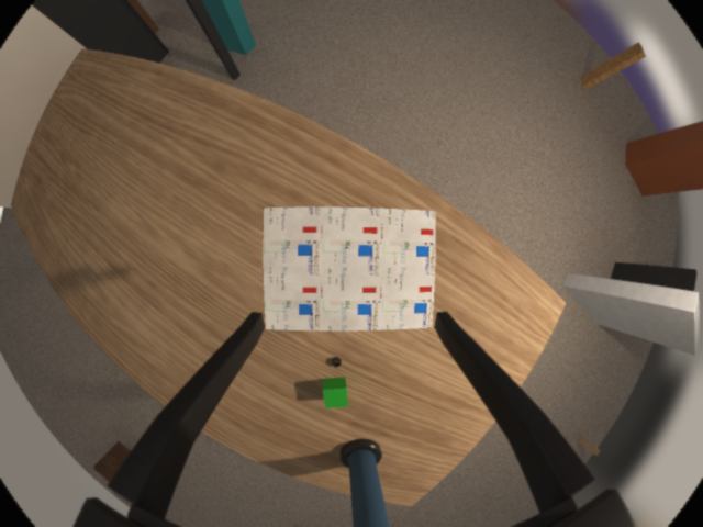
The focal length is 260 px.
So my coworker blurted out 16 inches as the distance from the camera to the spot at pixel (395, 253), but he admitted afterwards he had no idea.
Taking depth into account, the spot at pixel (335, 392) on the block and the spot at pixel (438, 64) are 74.2 inches apart.
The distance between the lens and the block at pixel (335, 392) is 15.6 inches.
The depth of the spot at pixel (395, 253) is 16.9 inches.
